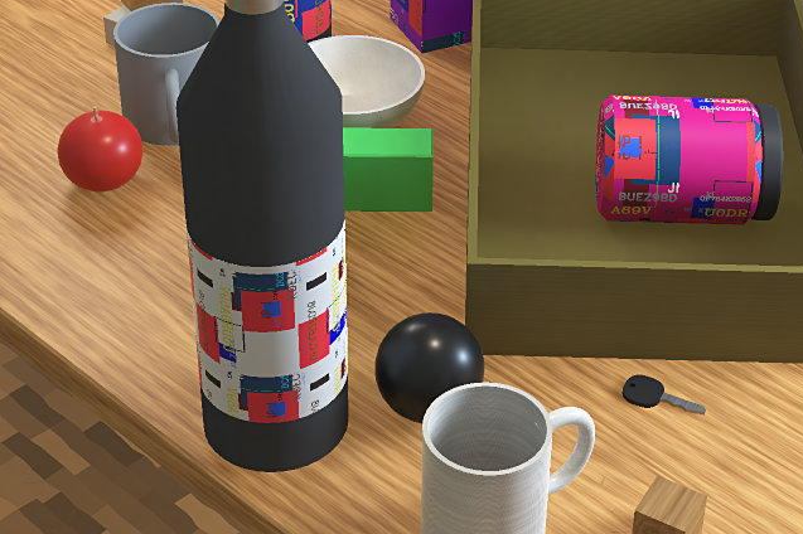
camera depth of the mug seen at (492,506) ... 34.4 inches
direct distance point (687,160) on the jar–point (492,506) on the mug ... 13.2 inches
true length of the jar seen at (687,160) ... 5 inches
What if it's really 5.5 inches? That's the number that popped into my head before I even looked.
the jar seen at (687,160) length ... 5 inches
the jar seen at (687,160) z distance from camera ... 44.4 inches
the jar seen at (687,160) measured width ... 3.4 inches
